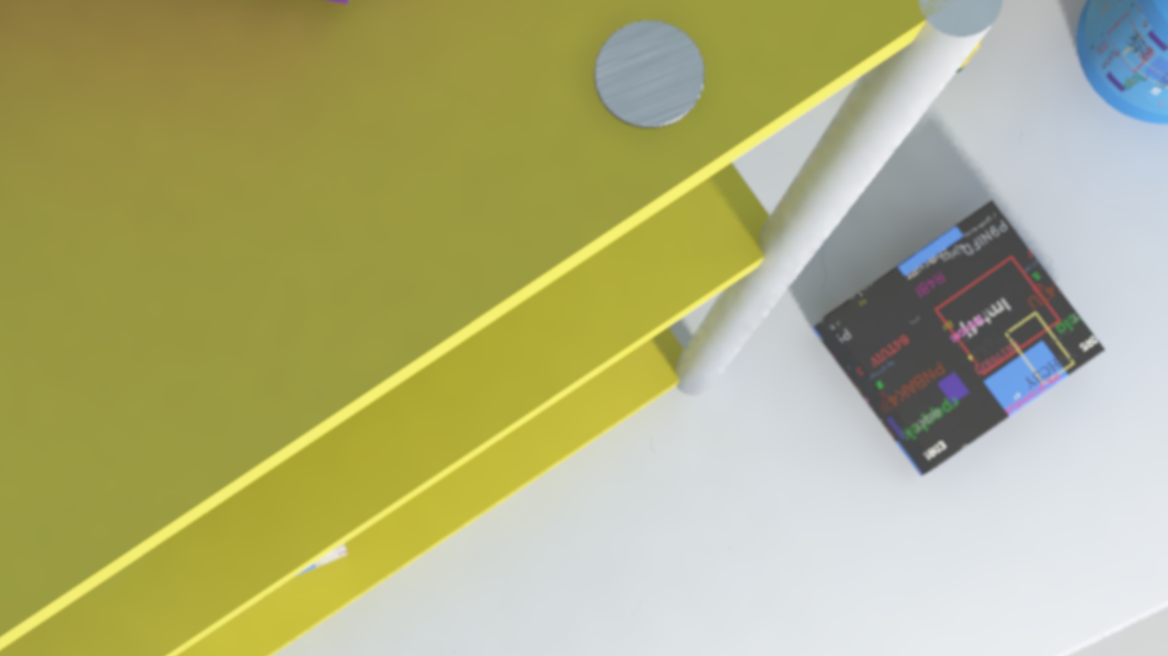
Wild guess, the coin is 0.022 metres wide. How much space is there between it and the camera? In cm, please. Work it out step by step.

True size ~ 2.3 cm
Edges: (594, 74), (704, 74)
Size in the image = 704 - 594 = 110 px
Focal length ~ 2600 px
Depth = focal length * true size / size in the image = 2600 * 2.3 / 110 = 54.4 cm
